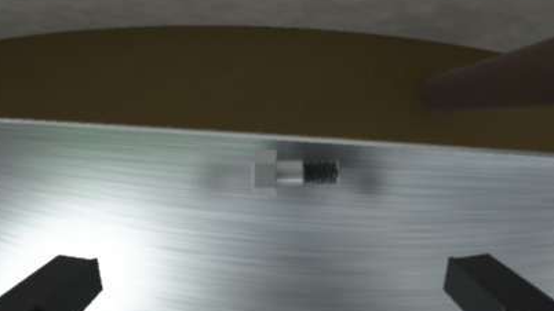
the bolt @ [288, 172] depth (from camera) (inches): 6.1
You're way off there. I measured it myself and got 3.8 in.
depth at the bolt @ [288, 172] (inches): 3.8
